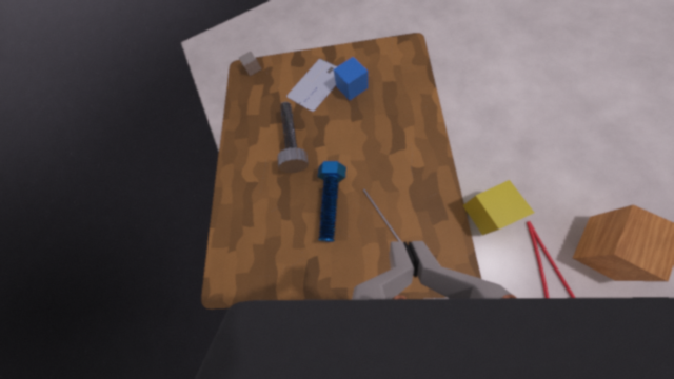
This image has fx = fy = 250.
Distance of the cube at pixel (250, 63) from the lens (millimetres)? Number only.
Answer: 388
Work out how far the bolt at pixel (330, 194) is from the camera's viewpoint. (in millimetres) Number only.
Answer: 296
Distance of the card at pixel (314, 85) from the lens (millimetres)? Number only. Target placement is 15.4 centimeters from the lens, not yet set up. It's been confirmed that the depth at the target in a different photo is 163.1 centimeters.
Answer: 381
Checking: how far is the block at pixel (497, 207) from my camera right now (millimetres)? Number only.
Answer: 251
